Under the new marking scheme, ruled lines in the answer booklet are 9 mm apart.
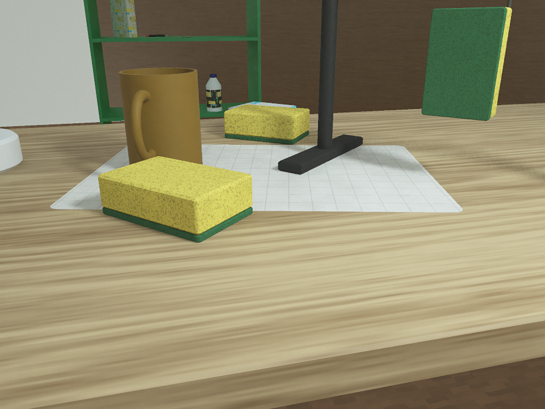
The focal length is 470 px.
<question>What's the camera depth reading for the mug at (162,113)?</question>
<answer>479 mm or so.</answer>
